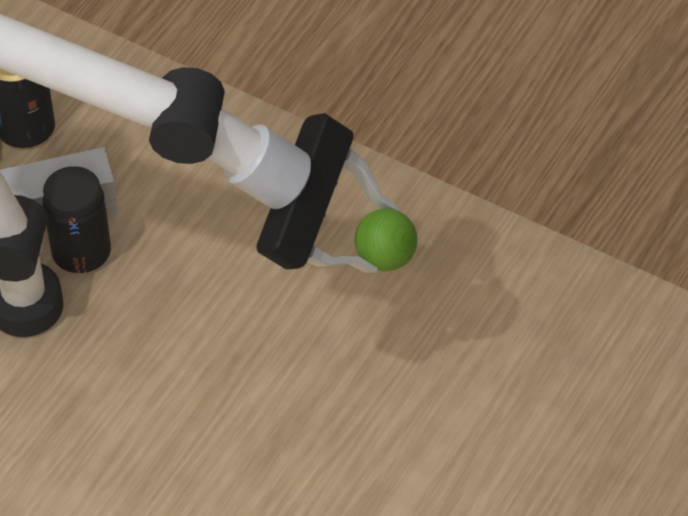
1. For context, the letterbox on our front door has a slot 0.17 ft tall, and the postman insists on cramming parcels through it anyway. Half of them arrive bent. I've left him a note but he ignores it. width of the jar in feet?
0.2 ft.
